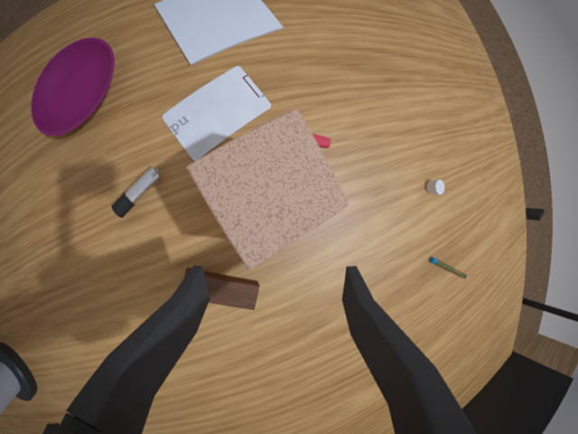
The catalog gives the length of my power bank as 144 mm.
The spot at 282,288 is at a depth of 221 mm.
